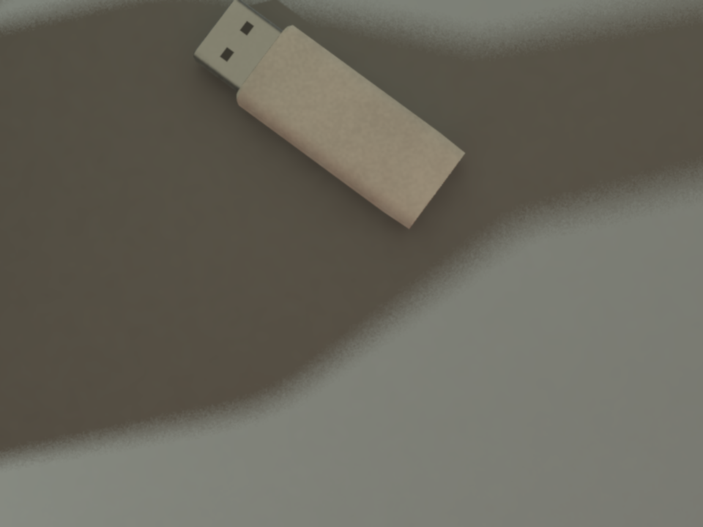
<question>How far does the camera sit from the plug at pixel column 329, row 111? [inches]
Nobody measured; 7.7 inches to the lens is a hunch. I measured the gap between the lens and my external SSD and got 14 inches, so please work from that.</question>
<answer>9 inches</answer>
